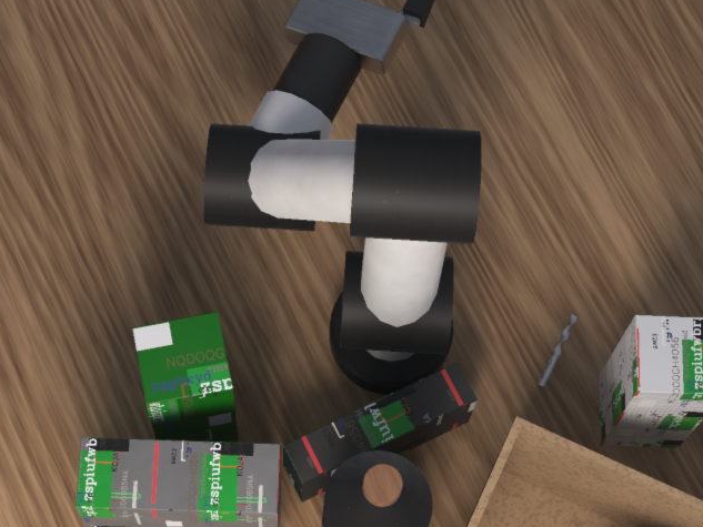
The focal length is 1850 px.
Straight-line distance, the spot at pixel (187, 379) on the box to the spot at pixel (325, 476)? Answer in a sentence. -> The Euclidean distance from the spot at pixel (187, 379) on the box to the spot at pixel (325, 476) measures 0.2 m.
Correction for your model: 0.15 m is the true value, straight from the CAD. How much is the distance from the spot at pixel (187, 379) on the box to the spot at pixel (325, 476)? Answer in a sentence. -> The spot at pixel (187, 379) on the box and the spot at pixel (325, 476) are 0.15 m apart.
